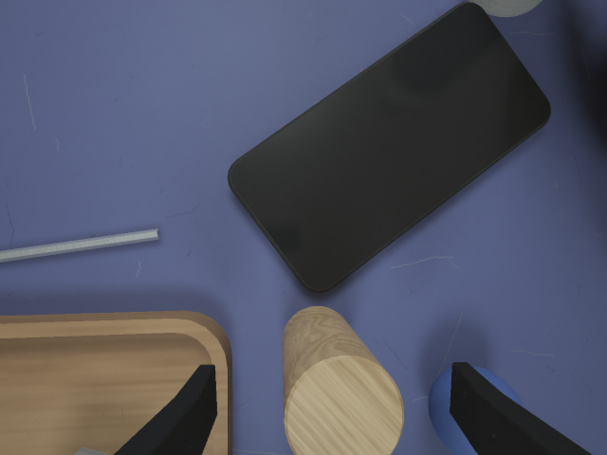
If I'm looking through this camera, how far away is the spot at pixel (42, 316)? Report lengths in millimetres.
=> ~145mm
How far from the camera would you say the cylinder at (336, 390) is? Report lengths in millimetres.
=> ~90mm
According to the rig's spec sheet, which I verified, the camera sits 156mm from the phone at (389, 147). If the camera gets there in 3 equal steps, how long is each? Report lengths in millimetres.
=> 52mm
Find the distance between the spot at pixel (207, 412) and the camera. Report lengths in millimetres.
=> ~98mm
